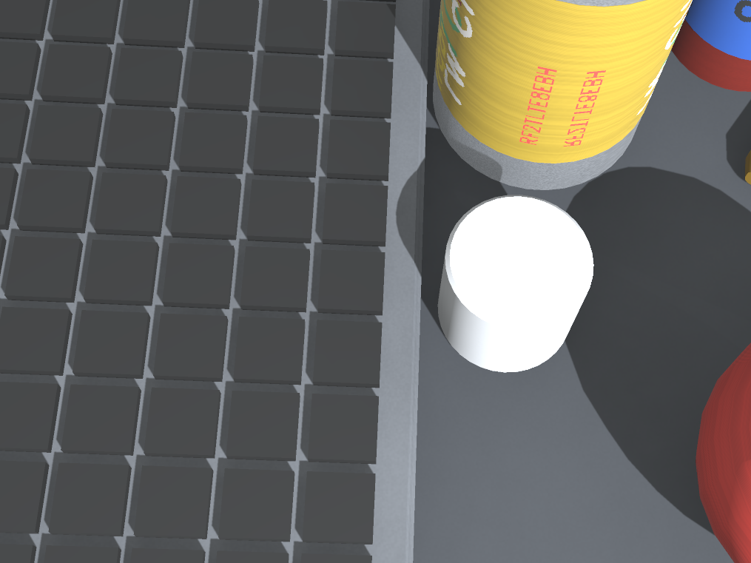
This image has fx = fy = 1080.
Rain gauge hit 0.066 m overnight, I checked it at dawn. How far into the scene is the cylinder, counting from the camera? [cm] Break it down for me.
Actual size ≈ 3.4 cm
Edges: (445, 251), (577, 314)
Size in pixels = √((577 - 445)² + (314 - 251)²) = 146 px
Distance = focal length · actual size / size in pixels = 1080 · 3.4 / 146 = 25.2 cm
